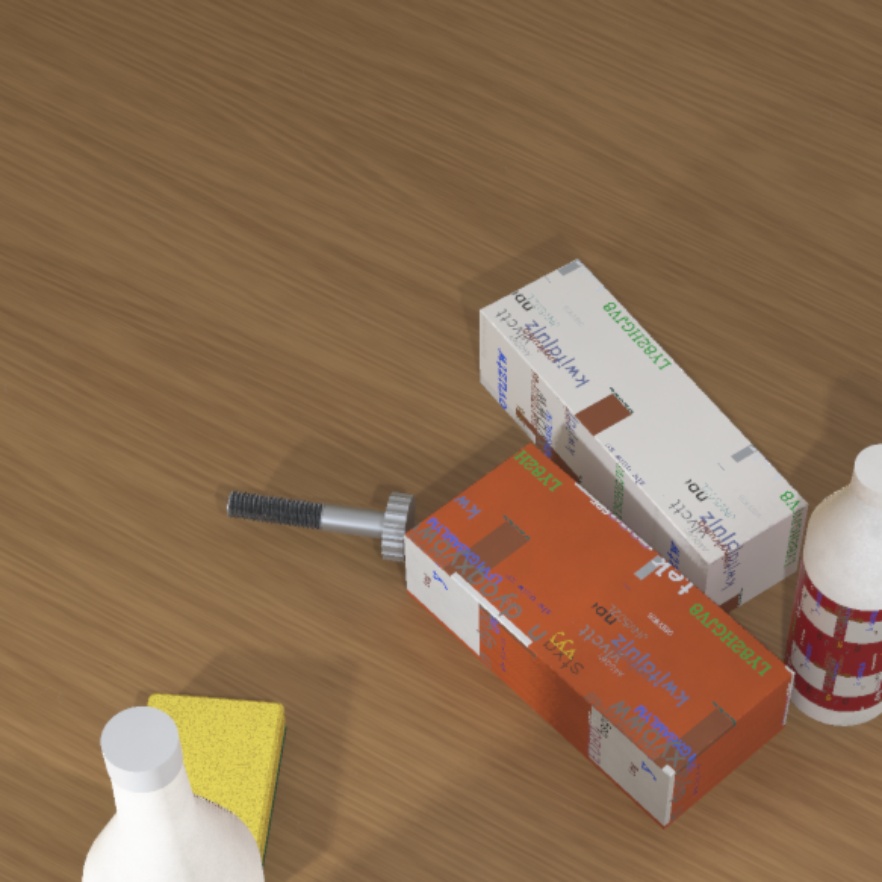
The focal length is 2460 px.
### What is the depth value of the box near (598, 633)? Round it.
1.3 m

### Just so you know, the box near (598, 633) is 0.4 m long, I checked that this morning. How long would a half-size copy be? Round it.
0.2 m

